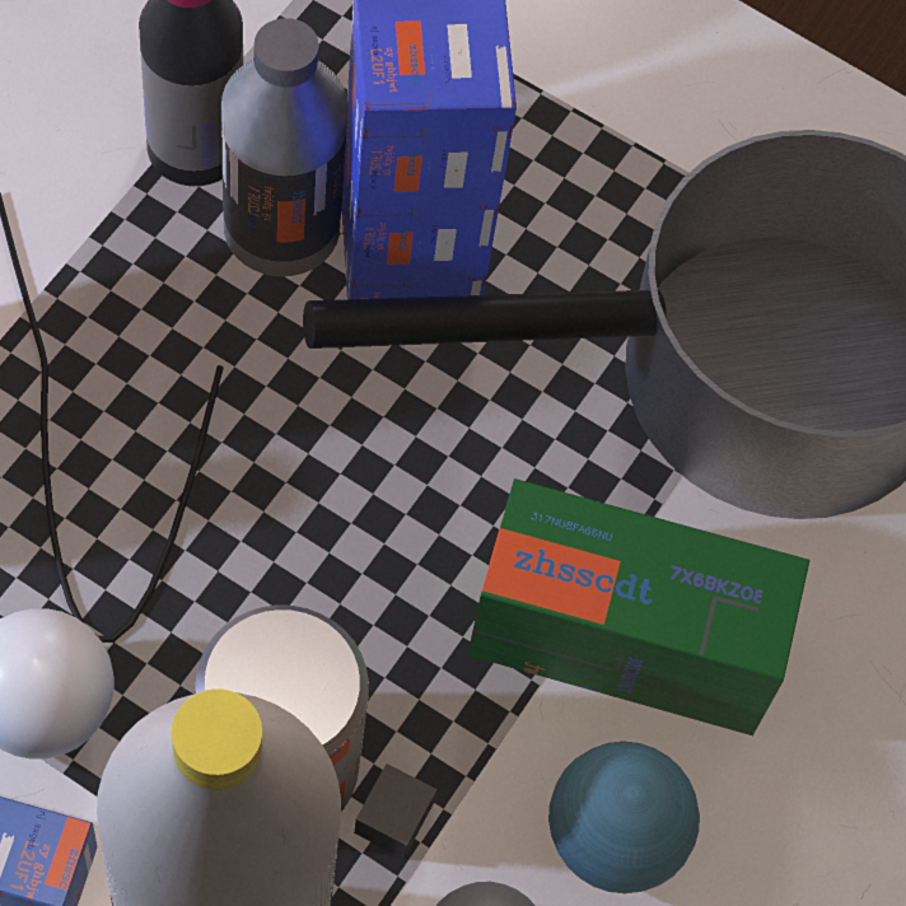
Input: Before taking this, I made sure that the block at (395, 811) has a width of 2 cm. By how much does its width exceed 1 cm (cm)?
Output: 1
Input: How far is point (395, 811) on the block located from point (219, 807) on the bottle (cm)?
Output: 21
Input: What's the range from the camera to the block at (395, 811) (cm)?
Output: 78
